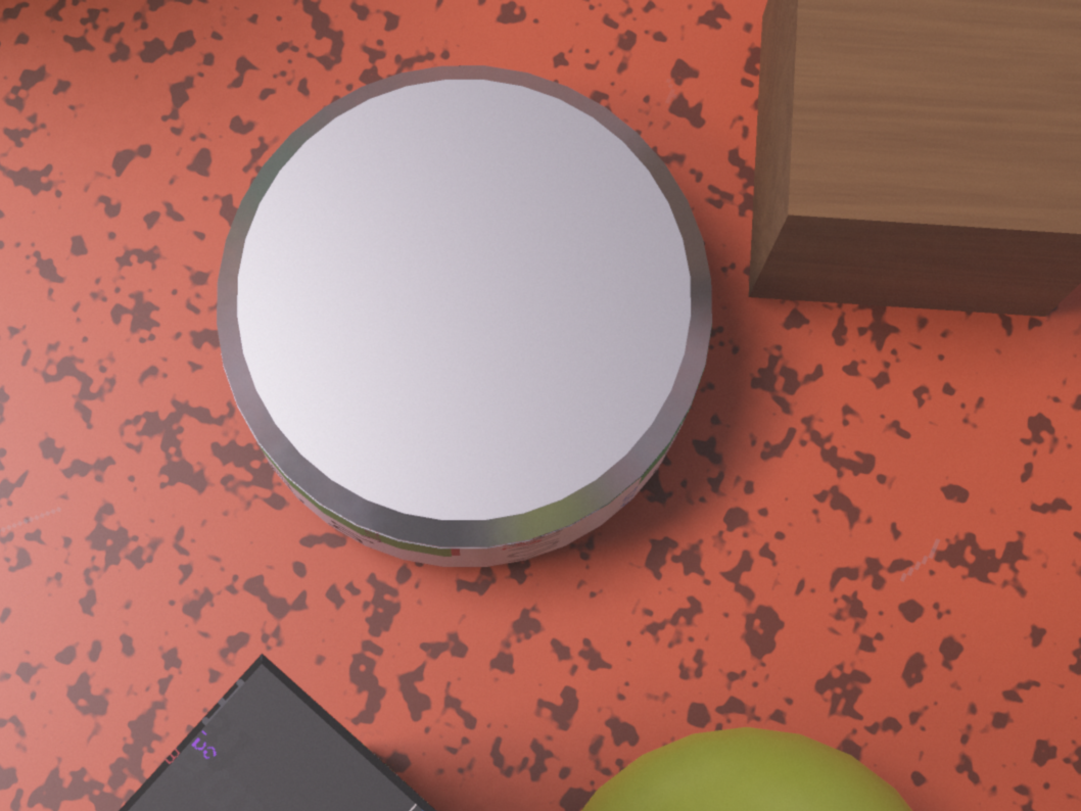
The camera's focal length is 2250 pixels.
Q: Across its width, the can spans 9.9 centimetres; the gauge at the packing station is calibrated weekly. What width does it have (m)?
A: No need to estimate: it's 0.099 m.
